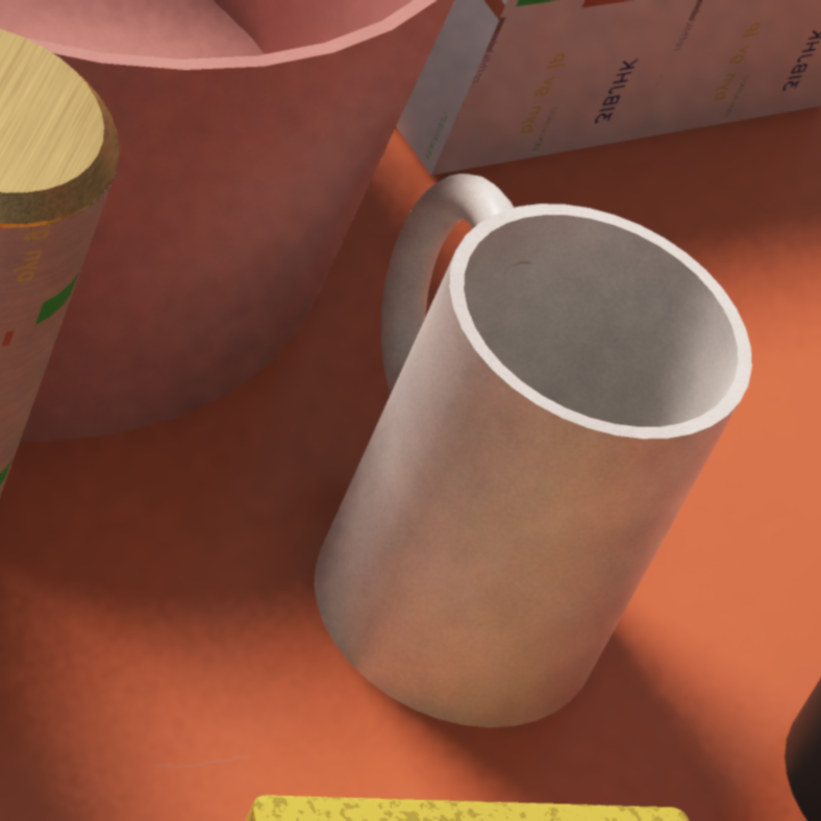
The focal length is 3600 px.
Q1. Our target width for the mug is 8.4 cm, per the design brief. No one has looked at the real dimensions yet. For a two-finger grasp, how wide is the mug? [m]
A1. Approximately 0.066m

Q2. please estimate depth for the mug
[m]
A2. Approximately 0.729m

